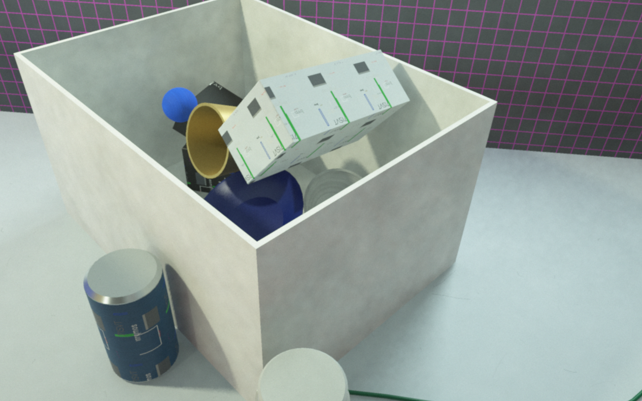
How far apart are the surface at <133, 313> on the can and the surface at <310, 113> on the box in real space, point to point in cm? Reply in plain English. Somewhere around 23.1 centimetres.
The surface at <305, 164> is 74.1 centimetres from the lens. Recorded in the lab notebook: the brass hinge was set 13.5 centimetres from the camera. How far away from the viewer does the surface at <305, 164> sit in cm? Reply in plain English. It's 74.1 centimetres, as stated.
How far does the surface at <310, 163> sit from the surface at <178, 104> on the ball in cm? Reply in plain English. It comes to 21.4 centimetres.
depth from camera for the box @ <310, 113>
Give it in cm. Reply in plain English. The camera is 45.5 centimetres from the box @ <310, 113>.
